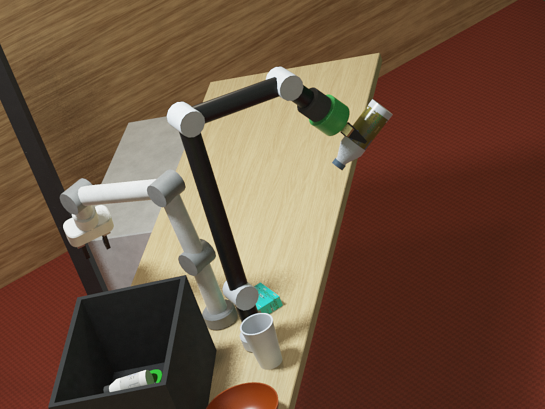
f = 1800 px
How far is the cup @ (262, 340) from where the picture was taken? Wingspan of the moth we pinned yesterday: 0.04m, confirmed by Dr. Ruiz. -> 3.95m
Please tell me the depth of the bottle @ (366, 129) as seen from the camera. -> 4m
